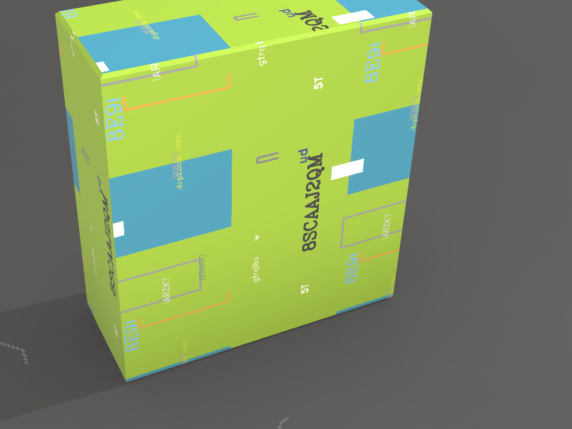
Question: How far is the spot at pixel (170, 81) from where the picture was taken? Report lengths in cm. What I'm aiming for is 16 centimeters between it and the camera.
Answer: 19.8

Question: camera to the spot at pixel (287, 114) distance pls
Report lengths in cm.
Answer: 21.7

